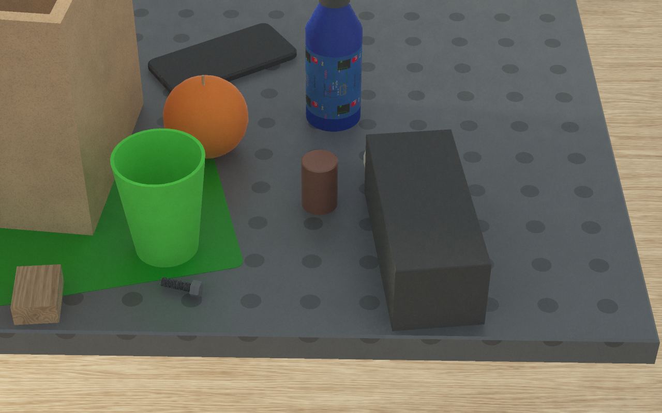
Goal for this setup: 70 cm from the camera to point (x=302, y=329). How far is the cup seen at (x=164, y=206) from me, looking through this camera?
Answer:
approximately 105.1 cm
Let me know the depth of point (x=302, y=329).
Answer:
approximately 105.3 cm
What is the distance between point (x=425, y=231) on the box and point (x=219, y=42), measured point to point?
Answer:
approximately 41.9 cm
